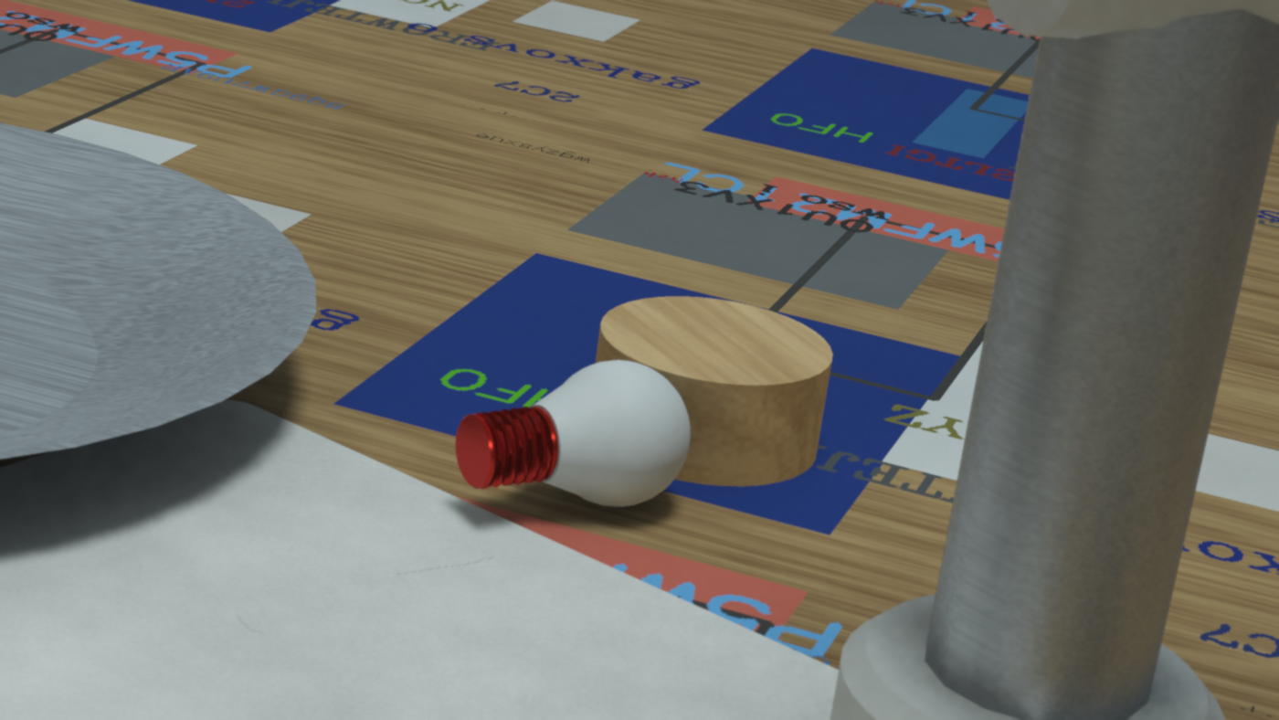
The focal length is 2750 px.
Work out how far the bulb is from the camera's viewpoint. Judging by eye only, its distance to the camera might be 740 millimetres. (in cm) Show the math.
True size ~ 2.7 cm
Endpoints: (553, 391), (599, 503)
Size in the image = sqrt((599 - 553)**2 + (503 - 391)**2) = 121 px
Distance from the camera = focal length * true size / size in the image = 2750 * 2.7 / 121 = 61.4 cm
